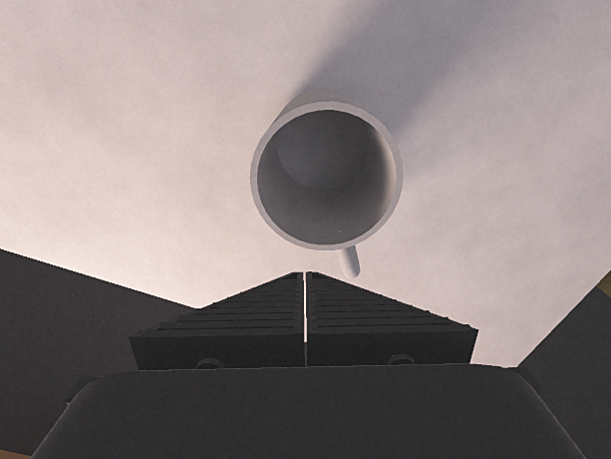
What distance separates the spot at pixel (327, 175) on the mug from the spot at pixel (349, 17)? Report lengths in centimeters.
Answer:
8.9 centimeters
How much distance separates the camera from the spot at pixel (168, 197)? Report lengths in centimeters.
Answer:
24 centimeters
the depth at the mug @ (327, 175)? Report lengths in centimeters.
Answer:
22.6 centimeters
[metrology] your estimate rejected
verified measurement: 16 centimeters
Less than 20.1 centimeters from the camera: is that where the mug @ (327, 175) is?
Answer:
yes
